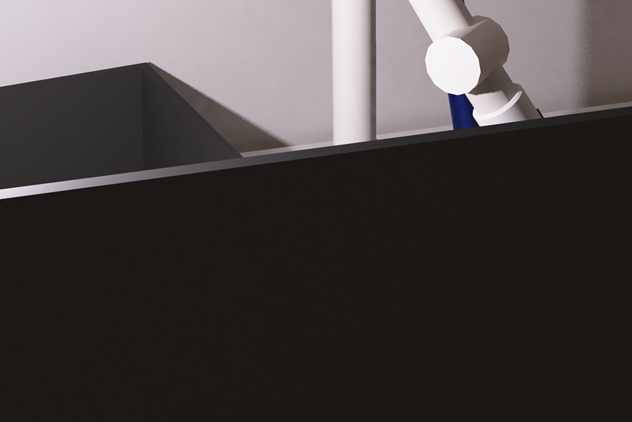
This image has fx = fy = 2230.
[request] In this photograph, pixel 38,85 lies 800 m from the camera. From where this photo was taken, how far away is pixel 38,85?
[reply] That 800 m doesn't fit this picture. I'd estimate 3.2 m.
